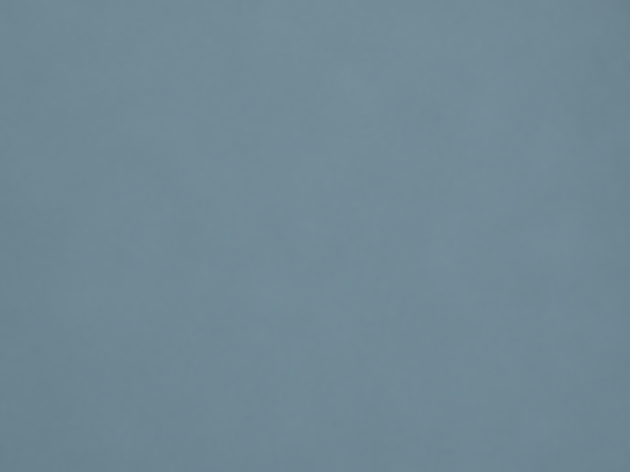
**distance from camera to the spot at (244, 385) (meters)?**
0.096

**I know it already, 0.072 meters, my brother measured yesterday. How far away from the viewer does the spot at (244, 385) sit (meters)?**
0.072

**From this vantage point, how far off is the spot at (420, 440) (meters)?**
0.07

